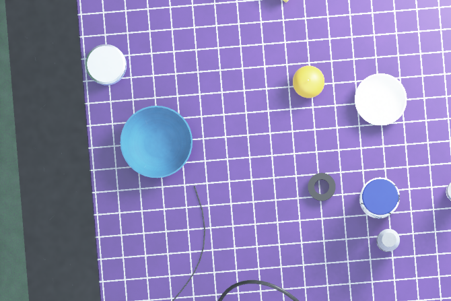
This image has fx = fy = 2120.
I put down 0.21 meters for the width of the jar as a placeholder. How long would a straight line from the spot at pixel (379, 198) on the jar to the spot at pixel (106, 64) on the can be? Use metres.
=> 0.65 meters.
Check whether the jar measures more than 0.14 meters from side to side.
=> No.
